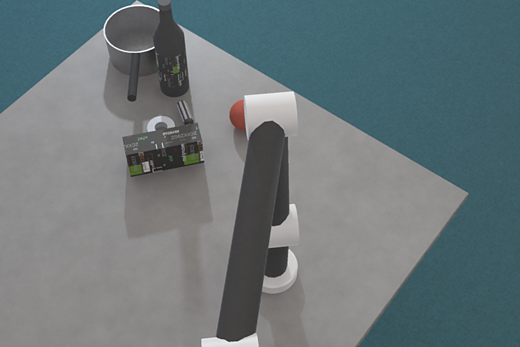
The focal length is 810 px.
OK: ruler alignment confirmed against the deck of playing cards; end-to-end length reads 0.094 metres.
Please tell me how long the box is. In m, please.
Around 0.18 metres
